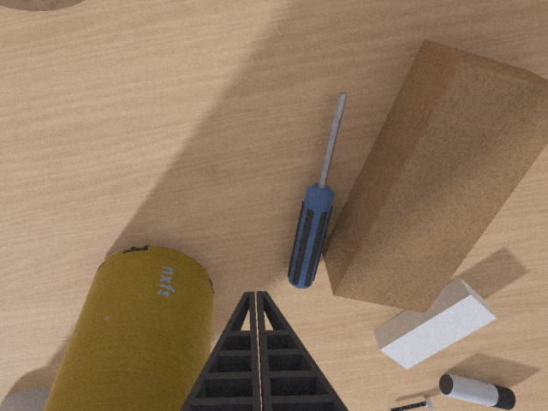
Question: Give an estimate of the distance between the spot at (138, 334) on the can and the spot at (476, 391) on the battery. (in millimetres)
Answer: approximately 235 millimetres

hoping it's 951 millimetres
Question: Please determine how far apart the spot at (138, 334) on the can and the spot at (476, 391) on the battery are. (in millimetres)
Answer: approximately 235 millimetres

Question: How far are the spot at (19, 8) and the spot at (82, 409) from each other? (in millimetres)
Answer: approximately 147 millimetres

